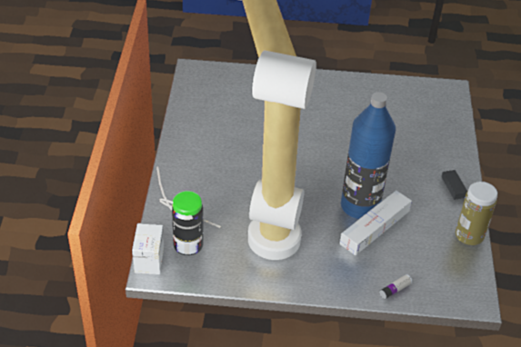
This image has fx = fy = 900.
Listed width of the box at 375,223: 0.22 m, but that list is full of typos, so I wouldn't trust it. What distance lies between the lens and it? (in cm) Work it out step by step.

True span ≈ 5.0 cm
Edge pixels: (368, 213), (383, 231)
Apparent span = √((383 − 368)² + (231 − 213)²) = 23 px
Distance = focal length × true span / apparent span = 900 × 5.0 / 23 = 195.7 cm
